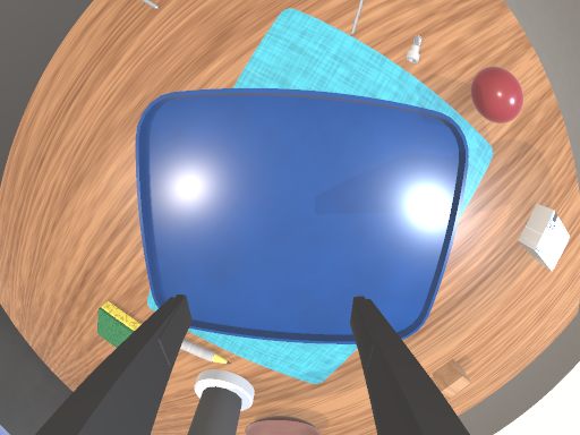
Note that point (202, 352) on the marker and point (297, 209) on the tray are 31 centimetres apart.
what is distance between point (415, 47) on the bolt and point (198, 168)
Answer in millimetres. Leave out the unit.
324
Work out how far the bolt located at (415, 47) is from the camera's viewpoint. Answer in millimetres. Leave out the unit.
240
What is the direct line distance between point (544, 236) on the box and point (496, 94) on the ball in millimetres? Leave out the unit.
261
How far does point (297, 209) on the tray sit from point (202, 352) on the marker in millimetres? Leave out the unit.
310
